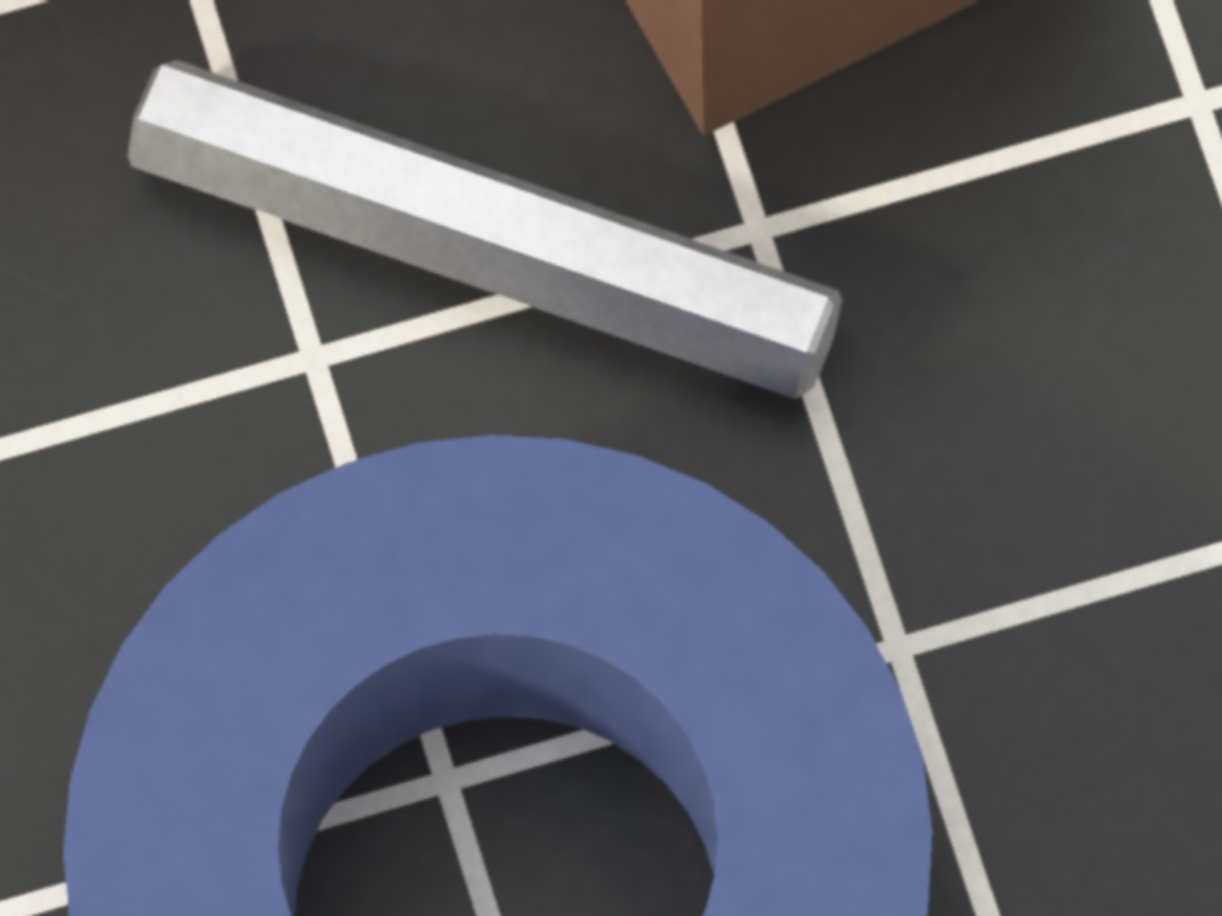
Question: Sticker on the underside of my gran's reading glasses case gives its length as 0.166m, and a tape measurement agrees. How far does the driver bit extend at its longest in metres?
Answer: Roughly 0.056m

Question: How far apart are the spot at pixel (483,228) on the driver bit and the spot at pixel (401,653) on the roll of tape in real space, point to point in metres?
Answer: Roughly 0.04m

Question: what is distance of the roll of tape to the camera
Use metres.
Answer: Roughly 0.532m

